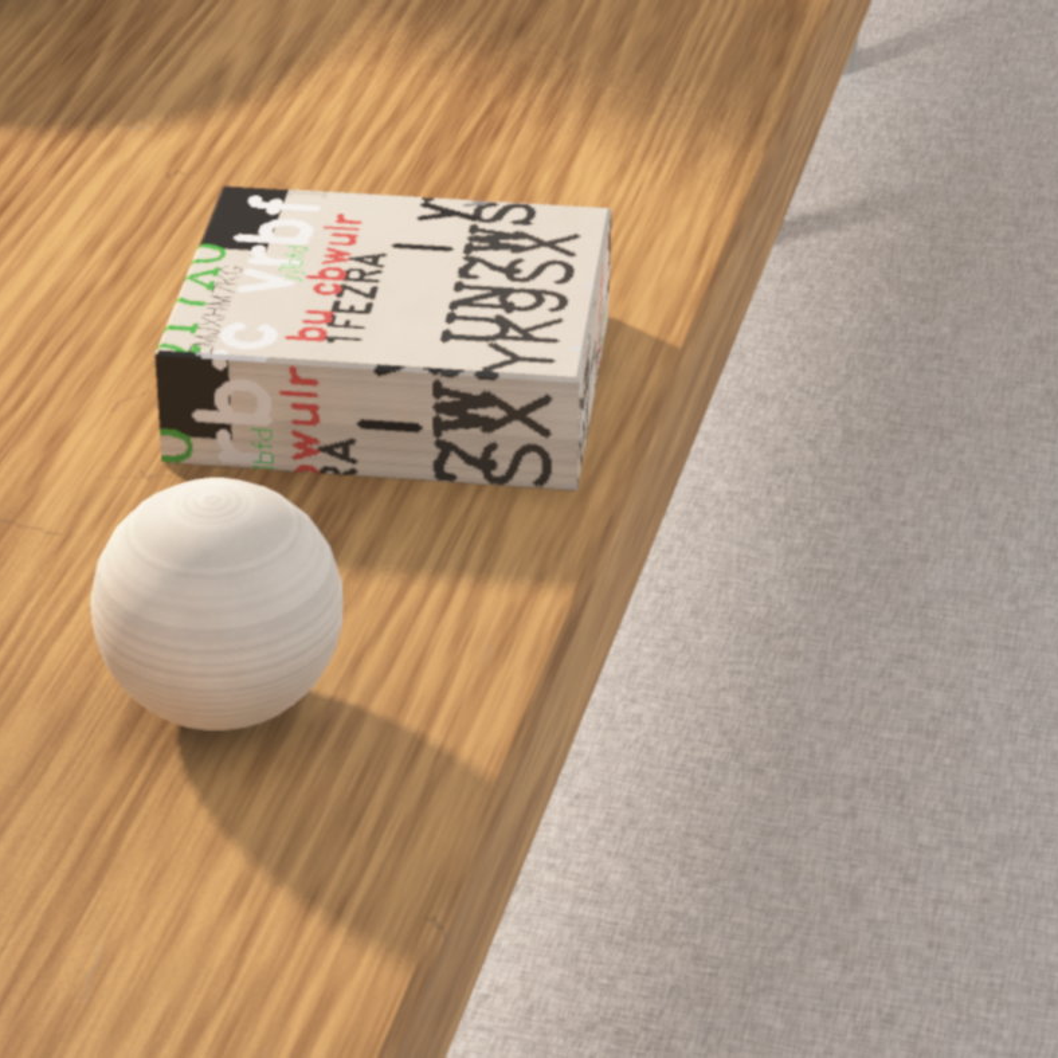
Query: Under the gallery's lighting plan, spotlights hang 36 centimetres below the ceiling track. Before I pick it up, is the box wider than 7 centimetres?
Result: Yes
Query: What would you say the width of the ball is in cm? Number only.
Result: 4
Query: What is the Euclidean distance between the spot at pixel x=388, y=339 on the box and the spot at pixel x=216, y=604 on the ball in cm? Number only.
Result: 10
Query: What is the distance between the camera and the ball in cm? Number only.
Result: 52
